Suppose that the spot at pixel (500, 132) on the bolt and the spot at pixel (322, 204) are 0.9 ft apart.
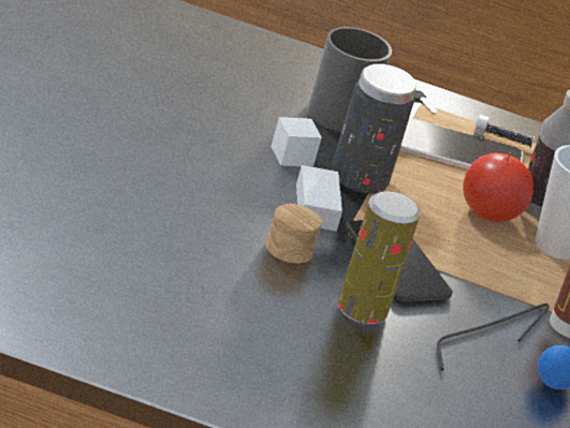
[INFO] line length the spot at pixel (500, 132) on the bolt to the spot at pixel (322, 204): 0.9 ft.
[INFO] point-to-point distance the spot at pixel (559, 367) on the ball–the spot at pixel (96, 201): 1.3 ft.
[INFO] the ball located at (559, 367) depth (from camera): 6 ft.
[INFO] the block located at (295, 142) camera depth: 6.7 ft.
